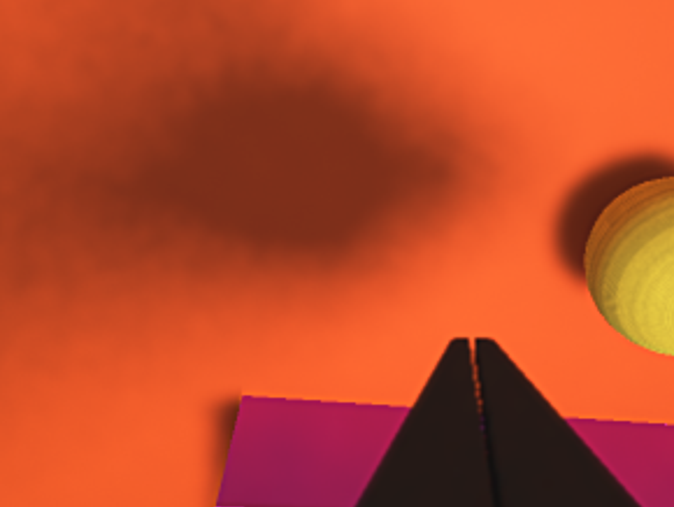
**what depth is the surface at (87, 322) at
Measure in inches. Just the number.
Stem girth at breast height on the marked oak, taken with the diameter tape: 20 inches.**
7.6

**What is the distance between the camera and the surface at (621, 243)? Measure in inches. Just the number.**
5.6

